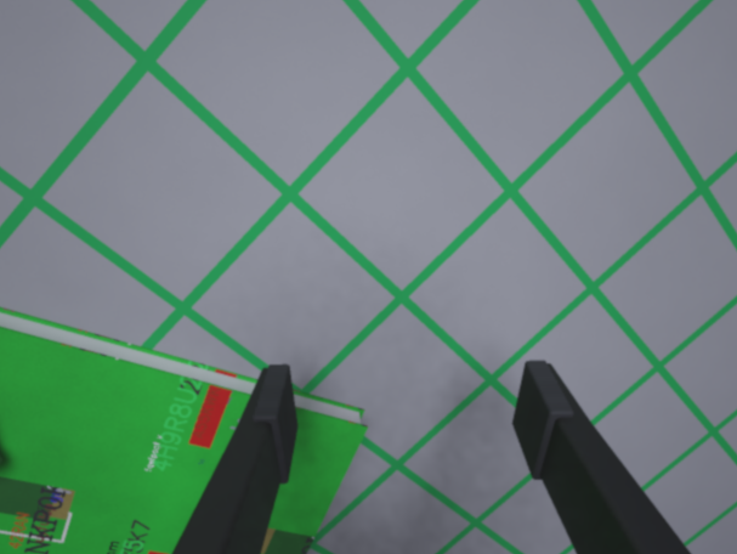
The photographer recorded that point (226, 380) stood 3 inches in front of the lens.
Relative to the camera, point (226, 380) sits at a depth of 3 inches.
